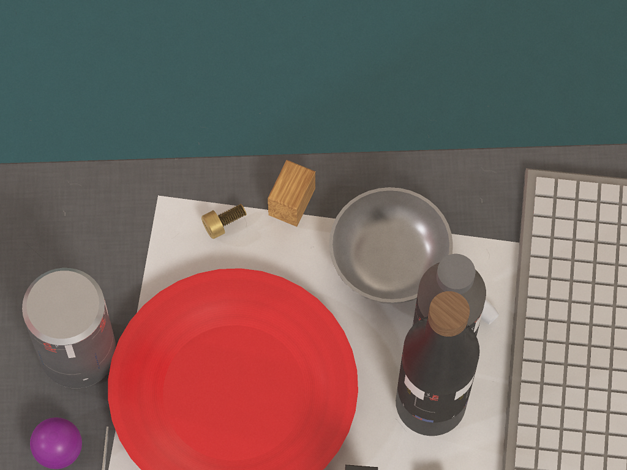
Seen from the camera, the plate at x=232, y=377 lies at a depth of 1.7 m.
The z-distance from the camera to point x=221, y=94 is 2.6 m.
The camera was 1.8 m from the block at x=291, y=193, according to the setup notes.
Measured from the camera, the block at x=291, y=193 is 1.8 m away.
